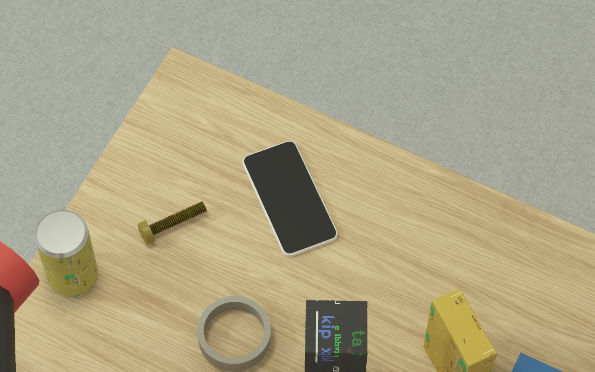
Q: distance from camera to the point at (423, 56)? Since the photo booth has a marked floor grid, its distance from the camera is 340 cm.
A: 340 cm
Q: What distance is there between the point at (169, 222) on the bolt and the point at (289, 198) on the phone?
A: 16 cm
